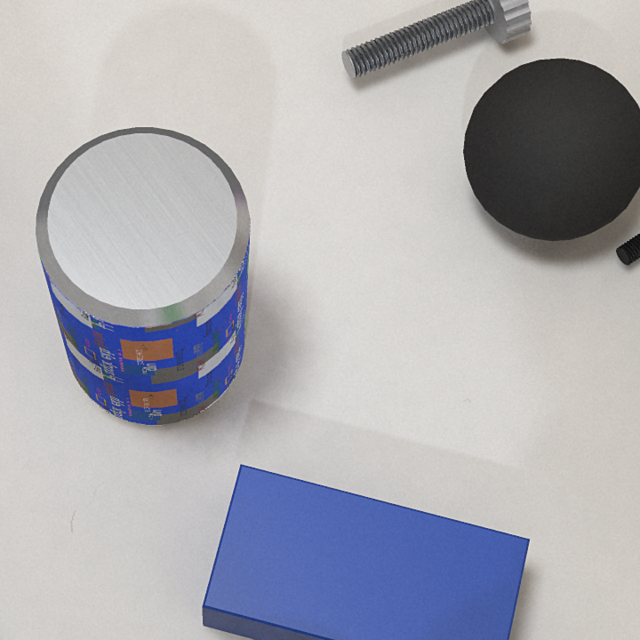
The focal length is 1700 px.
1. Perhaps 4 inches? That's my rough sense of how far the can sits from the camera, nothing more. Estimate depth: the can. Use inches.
20.2 inches
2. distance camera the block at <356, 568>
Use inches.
22.2 inches
